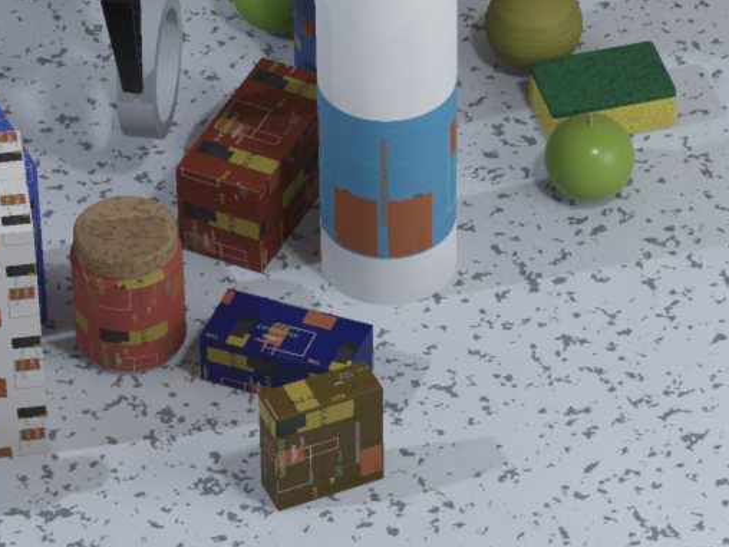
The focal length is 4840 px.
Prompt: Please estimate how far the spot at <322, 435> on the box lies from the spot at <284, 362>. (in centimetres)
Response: 9 cm

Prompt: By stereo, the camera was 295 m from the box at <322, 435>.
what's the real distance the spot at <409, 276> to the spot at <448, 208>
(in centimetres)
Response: 5 cm

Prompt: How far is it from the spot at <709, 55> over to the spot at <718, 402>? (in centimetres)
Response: 35 cm

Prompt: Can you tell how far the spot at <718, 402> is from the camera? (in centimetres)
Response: 304 cm

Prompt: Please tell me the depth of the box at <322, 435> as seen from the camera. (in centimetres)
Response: I think there's been a mix-up: it looks like 295 cm, not 295 m.

